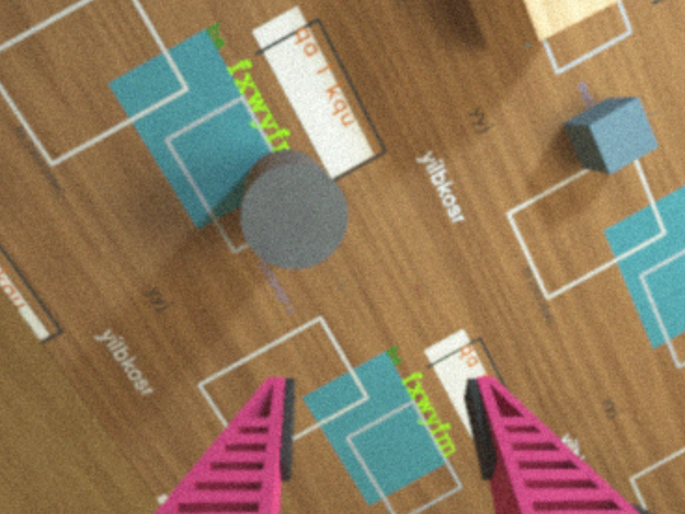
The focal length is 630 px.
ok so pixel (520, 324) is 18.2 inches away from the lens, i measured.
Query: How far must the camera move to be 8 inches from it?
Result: 10.2 inches.
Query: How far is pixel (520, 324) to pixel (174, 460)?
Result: 10.6 inches.
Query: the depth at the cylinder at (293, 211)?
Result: 12.6 inches.
